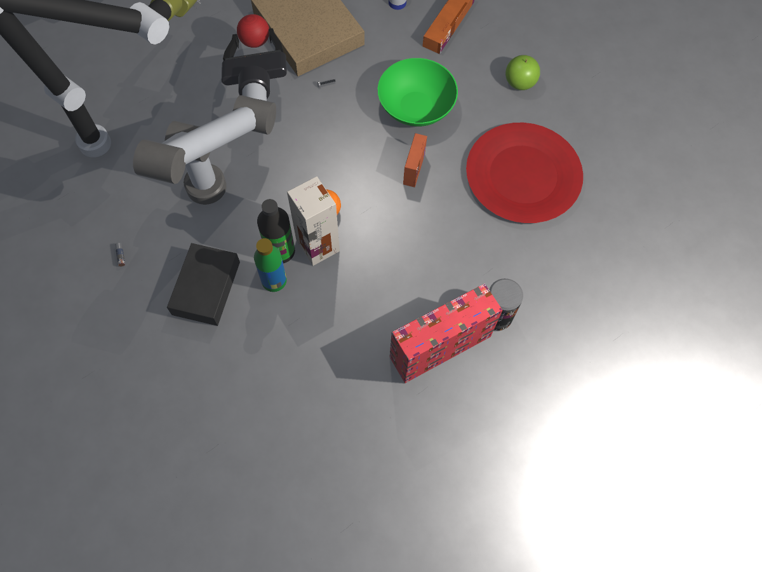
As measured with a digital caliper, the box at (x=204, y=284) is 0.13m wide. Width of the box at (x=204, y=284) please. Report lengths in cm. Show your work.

True span = 13.0 cm (as stated)
So the width is 13.0 cm.
